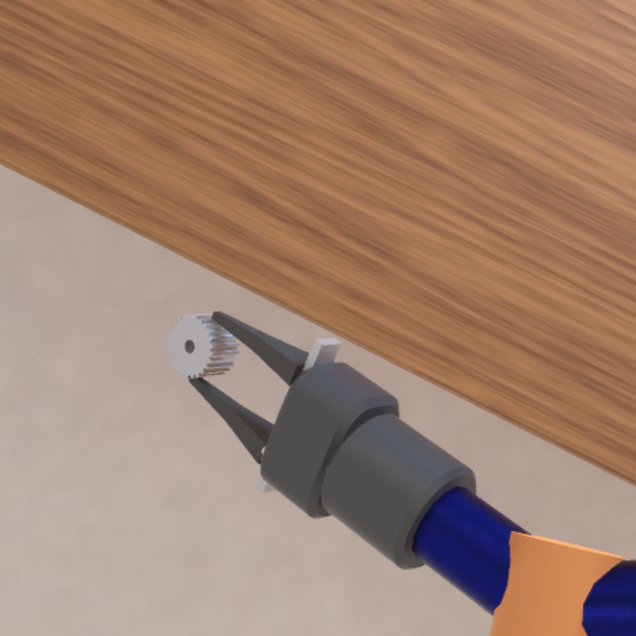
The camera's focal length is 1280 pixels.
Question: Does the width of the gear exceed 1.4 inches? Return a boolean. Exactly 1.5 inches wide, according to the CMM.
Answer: true

